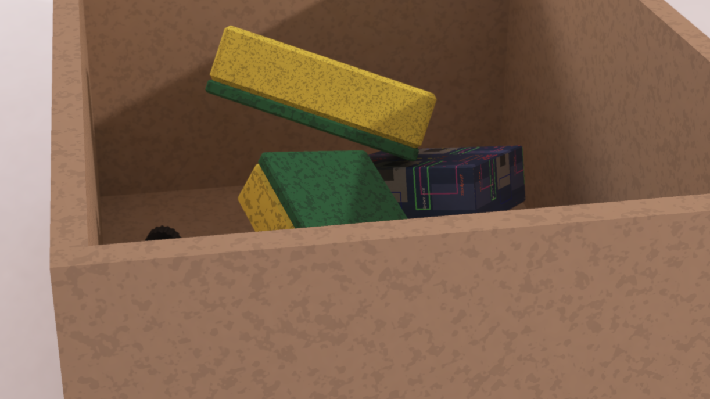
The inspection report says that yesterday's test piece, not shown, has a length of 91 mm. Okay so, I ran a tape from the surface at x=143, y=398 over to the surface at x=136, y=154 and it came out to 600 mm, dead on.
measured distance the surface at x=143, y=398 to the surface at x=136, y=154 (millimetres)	600
